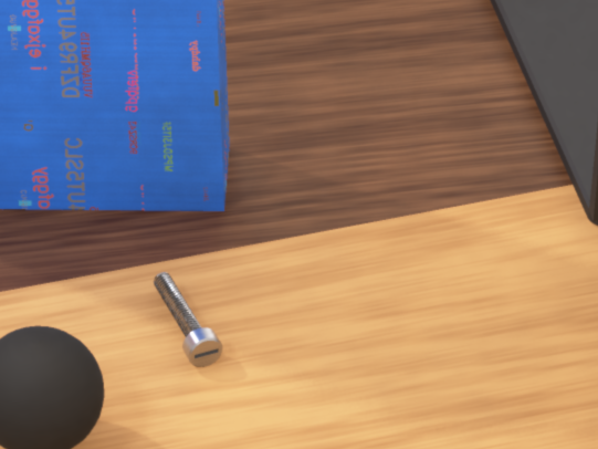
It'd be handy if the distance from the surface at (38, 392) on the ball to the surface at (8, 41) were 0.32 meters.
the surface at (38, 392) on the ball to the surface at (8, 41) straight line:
0.22 meters
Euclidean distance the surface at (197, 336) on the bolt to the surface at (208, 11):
0.17 meters
